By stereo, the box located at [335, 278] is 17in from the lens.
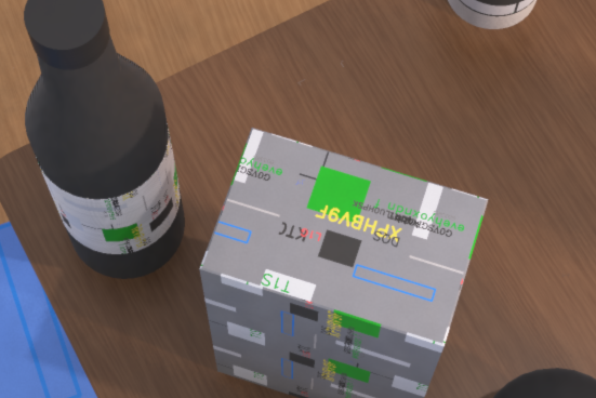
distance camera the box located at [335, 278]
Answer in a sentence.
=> Relative to the camera, the box located at [335, 278] sits at a depth of 17in.
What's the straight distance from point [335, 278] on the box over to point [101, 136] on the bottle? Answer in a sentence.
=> Going straight from point [335, 278] on the box to point [101, 136] on the bottle covers 3.4in.
